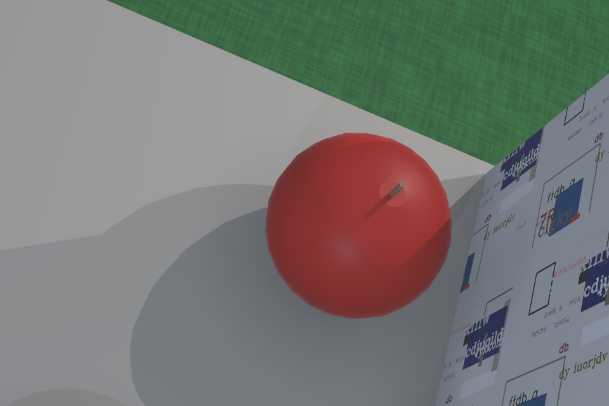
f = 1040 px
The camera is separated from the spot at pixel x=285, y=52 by 1.307 metres.
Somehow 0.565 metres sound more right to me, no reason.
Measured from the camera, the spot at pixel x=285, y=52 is 1.307 metres away.
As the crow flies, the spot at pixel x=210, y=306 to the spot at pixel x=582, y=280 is 0.168 metres.
